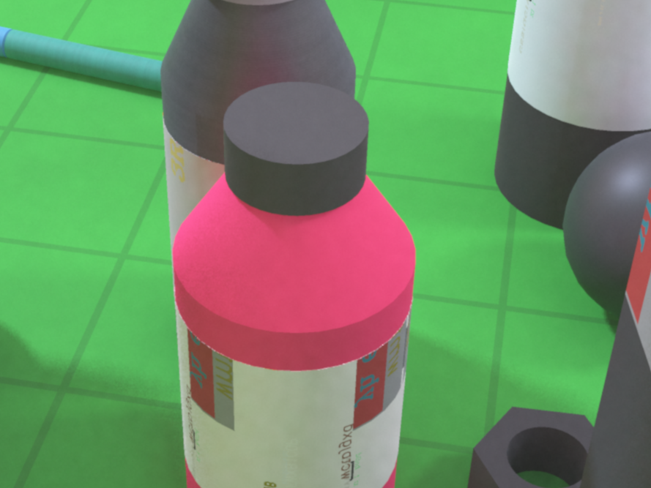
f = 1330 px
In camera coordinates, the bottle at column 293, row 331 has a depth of 27 centimeters.
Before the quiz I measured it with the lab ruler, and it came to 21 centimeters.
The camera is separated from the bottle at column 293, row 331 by 21 centimeters.
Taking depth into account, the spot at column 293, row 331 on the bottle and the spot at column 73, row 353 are 9 centimeters apart.
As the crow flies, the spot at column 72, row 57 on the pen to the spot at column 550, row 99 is 14 centimeters.
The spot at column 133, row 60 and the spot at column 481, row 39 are 10 centimeters apart.
